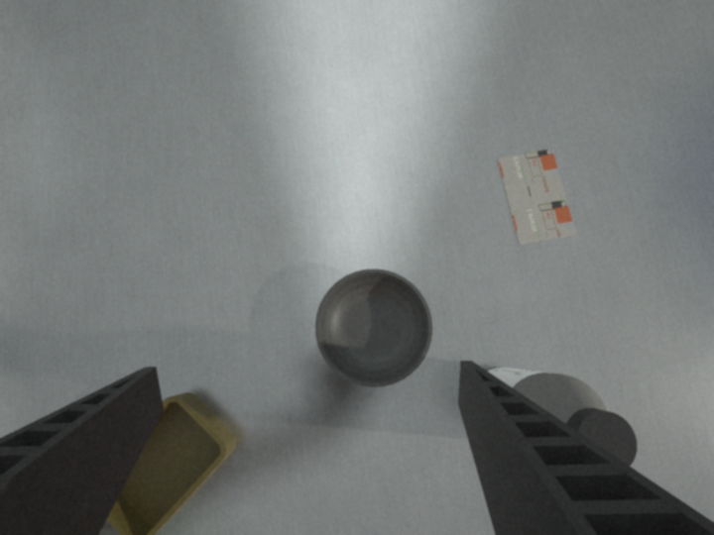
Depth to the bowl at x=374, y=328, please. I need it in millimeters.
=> 377 millimeters
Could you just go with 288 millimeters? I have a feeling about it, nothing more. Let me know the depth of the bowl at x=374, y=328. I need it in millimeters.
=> 377 millimeters
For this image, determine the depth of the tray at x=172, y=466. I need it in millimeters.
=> 355 millimeters
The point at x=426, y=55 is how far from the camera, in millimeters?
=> 432 millimeters
